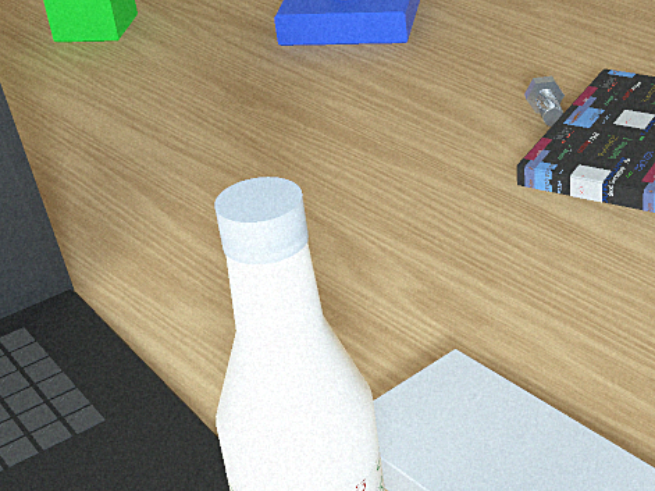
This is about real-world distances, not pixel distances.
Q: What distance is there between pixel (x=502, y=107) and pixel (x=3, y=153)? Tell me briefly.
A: The straight-line distance between pixel (x=502, y=107) and pixel (x=3, y=153) is 38.2 cm.
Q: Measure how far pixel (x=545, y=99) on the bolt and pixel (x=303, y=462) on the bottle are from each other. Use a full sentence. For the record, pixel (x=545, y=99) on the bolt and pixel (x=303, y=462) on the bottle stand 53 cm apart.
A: A string stretched from pixel (x=545, y=99) on the bolt to pixel (x=303, y=462) on the bottle would measure 53 cm.
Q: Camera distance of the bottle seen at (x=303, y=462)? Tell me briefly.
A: The depth of the bottle seen at (x=303, y=462) is 47.4 cm.
